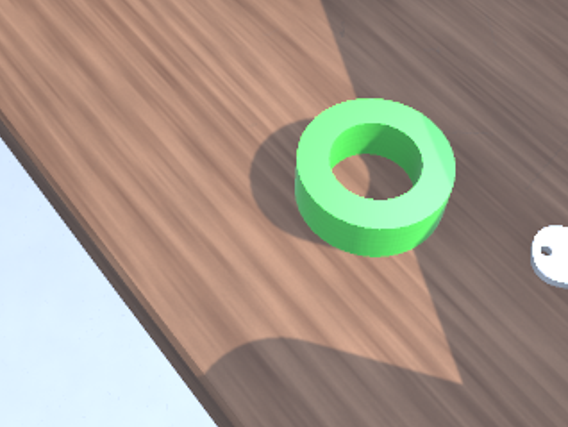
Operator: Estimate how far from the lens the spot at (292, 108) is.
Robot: Its depth is about 12.8 inches.
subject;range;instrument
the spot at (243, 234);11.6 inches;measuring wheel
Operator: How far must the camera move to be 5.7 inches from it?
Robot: Going by the figure you gave, it's 5.9 inches.
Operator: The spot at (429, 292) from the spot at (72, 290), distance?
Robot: 36.7 inches
